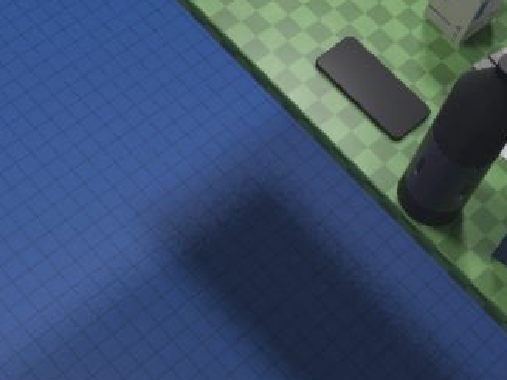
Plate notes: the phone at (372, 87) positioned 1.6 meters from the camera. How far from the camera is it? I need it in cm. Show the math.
Depth = 160.0 cm (from the question)
So the depth is 160.0 cm.
